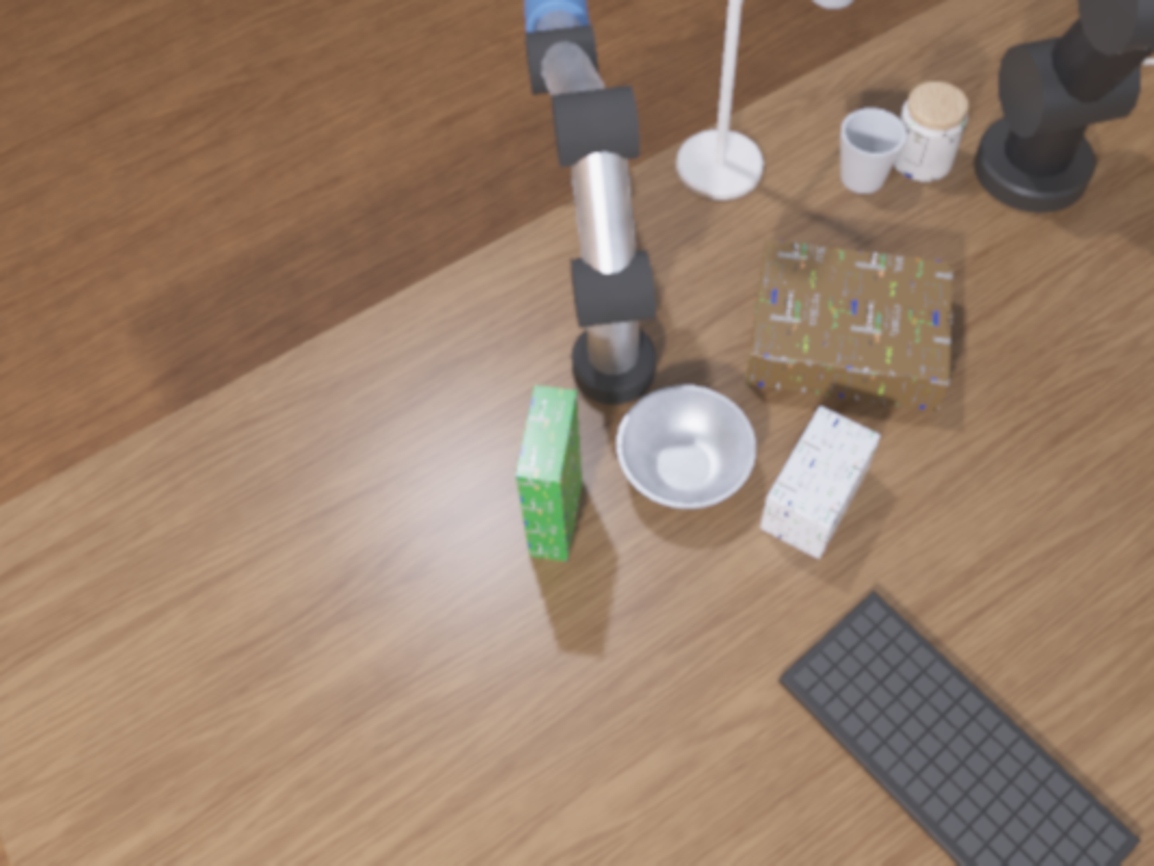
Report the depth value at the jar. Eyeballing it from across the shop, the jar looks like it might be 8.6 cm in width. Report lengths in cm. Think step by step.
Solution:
Physical span ≈ 6.6 cm
Edges: (902, 121), (957, 140)
Span in pixels = √((957 - 902)² + (140 - 121)²) = 58 px
Focal length ≈ 1200 px
Distance from the camera = focal length · physical span / span in pixels = 1200 · 6.6 / 58 = 136.6 cm
